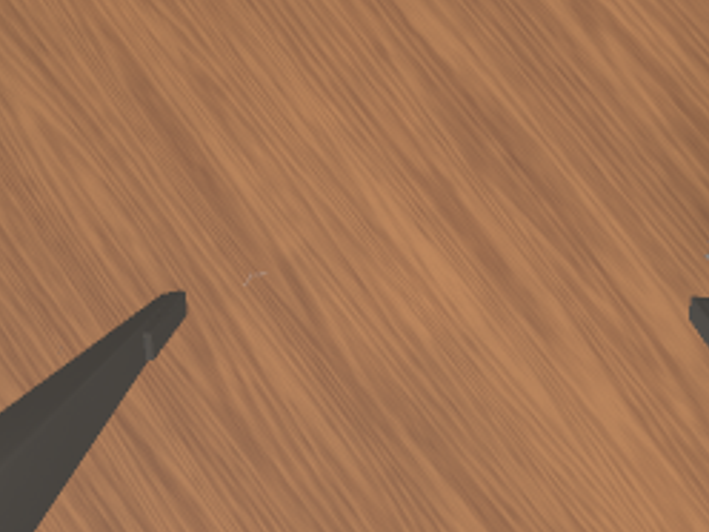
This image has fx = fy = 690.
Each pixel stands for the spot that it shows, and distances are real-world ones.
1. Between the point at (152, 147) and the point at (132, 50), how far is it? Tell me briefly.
It comes to 4 centimetres.
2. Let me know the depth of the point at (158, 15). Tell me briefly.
I'd say 27.8 centimetres.
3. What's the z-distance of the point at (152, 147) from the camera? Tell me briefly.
28.4 centimetres from the camera.
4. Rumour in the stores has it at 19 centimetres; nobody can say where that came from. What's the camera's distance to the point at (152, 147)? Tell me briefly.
Maybe 28.4 centimetres.
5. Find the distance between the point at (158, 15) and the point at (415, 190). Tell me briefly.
About 12.6 centimetres.
